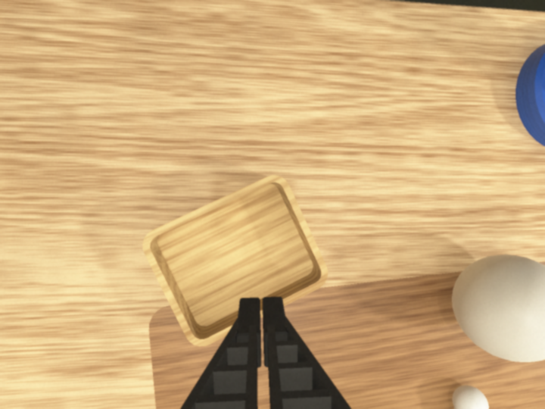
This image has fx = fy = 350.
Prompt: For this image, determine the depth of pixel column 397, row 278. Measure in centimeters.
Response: The distance from the camera to pixel column 397, row 278 is 26.2 cm.

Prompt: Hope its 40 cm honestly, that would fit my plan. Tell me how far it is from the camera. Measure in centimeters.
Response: Relative to the camera, pixel column 397, row 278 sits at a depth of 26.2 cm.

